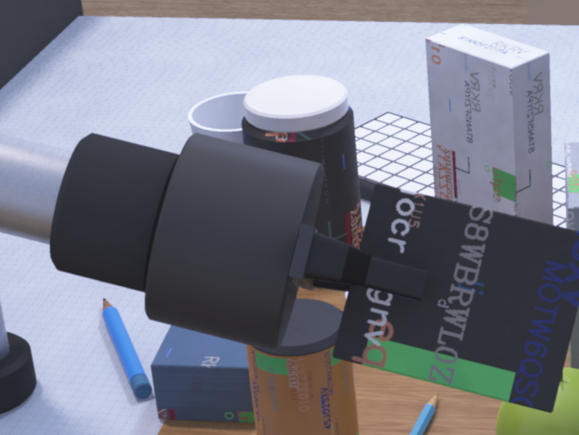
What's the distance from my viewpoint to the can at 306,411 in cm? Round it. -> approx. 108 cm
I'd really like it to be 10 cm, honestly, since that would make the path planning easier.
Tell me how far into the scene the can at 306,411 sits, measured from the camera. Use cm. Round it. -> approx. 108 cm
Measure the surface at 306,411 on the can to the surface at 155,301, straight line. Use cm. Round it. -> approx. 37 cm
